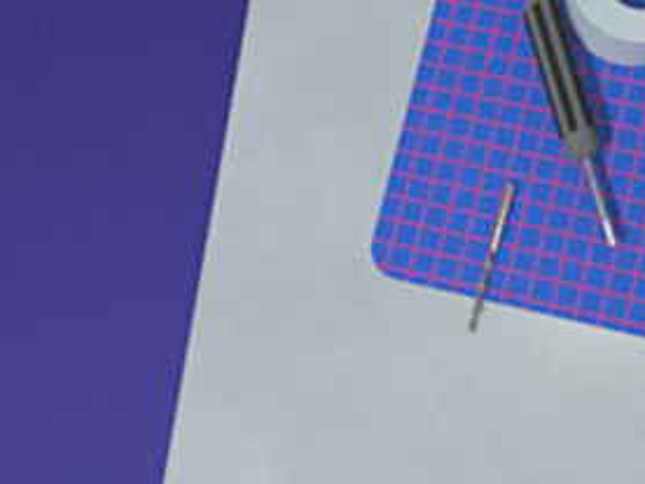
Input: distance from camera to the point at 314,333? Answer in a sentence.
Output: In camera coordinates, the point at 314,333 has a depth of 12 in.
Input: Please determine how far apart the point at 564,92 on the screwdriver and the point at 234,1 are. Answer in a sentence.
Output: Going straight from the point at 564,92 on the screwdriver to the point at 234,1 covers 40 in.
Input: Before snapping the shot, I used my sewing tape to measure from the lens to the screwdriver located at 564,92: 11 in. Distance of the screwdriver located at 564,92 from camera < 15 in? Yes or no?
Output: yes
